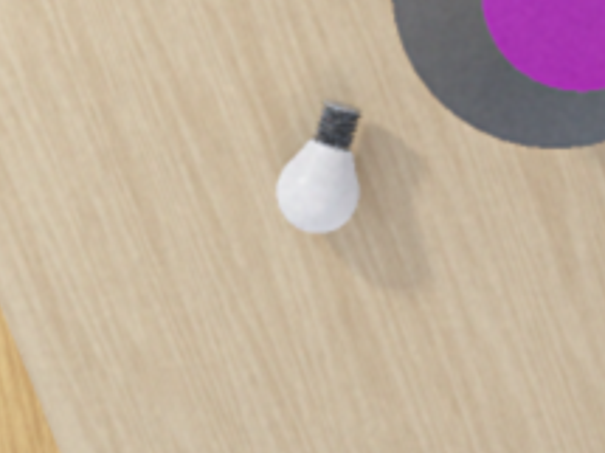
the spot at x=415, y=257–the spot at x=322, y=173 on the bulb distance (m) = 0.05
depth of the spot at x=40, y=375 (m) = 0.44
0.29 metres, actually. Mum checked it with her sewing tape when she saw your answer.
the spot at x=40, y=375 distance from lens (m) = 0.29
